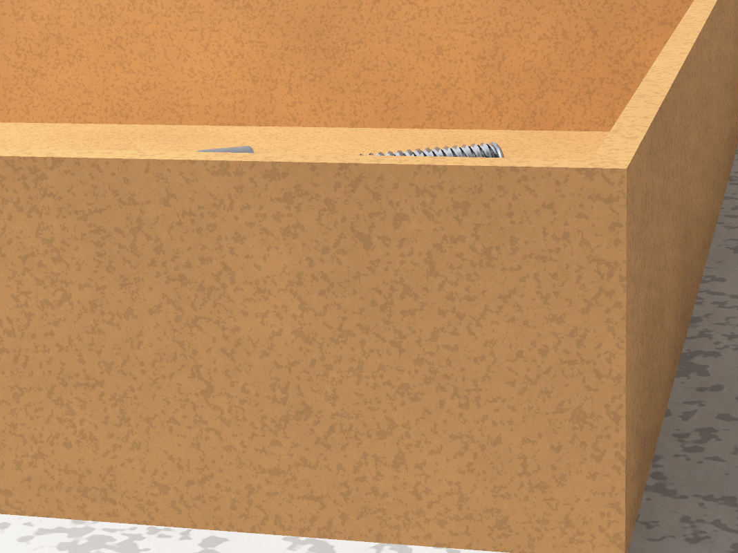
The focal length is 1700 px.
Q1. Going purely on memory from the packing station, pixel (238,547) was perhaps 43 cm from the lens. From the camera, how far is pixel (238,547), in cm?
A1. 33 cm.

